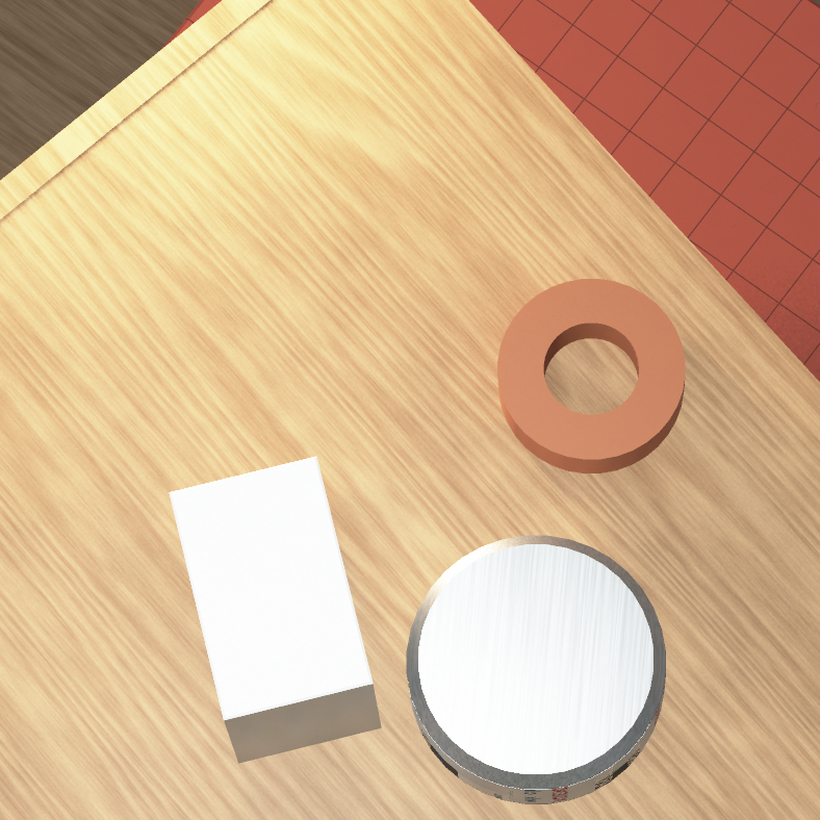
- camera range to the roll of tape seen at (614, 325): 1.64 meters.
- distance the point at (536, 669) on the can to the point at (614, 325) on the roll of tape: 0.13 meters.
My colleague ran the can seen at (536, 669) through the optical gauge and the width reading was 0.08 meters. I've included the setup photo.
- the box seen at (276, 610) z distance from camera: 1.49 meters.
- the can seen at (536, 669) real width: 0.08 meters.
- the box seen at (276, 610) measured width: 0.05 meters.
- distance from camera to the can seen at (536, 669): 1.52 meters.
